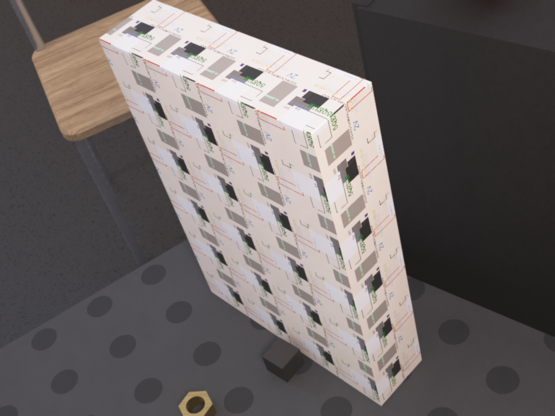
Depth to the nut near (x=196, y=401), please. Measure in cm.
Roughly 70.4cm from the viewpoint.
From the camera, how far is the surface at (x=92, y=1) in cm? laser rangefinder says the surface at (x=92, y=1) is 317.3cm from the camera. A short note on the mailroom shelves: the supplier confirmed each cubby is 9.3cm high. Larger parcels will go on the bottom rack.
Depth: 317.3cm.
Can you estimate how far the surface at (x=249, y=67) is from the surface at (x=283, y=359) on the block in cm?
I get 27.3cm.
